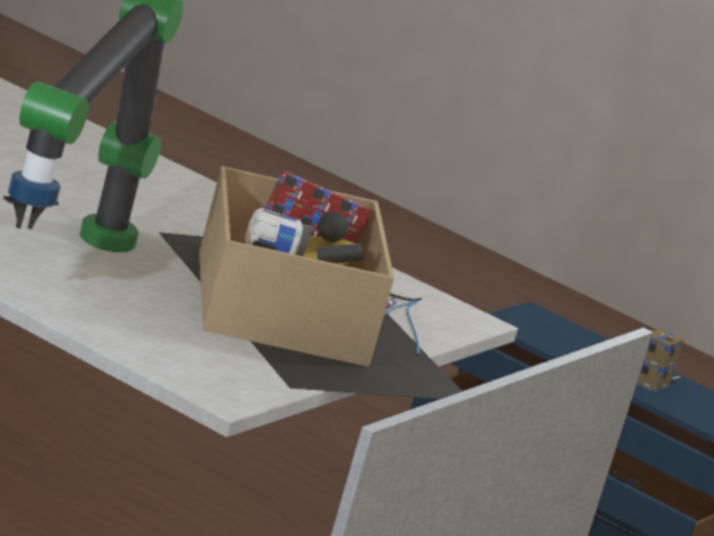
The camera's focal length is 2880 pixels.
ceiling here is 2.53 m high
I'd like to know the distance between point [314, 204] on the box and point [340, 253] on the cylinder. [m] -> 0.2 m
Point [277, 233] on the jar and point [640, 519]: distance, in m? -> 1.59 m
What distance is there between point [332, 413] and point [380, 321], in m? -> 2.32 m
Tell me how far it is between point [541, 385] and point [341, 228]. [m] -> 0.51 m
